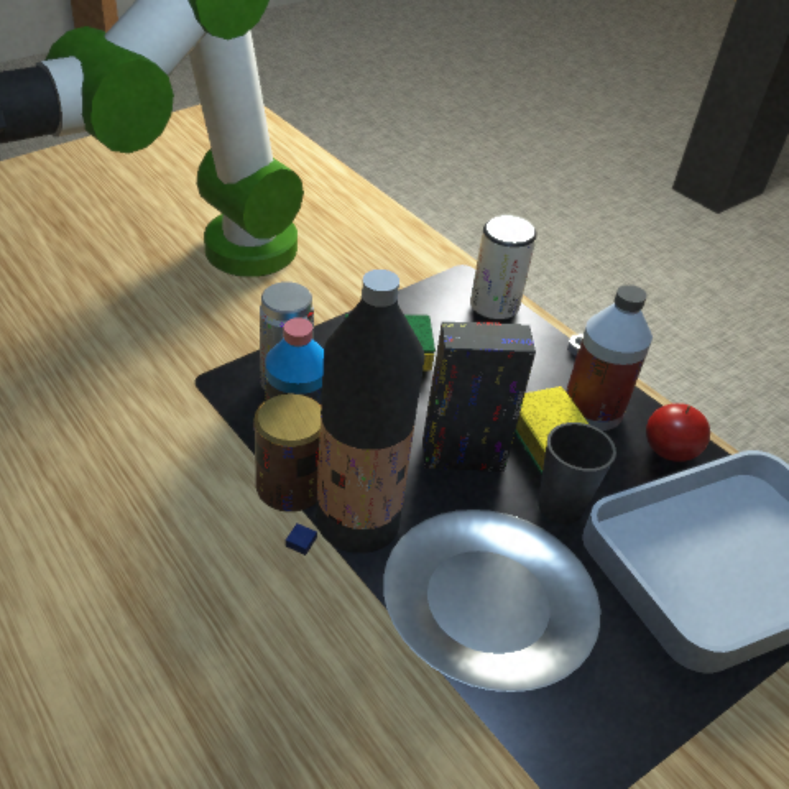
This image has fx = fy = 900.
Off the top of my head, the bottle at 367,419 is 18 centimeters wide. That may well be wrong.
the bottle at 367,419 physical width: 8.3 centimeters
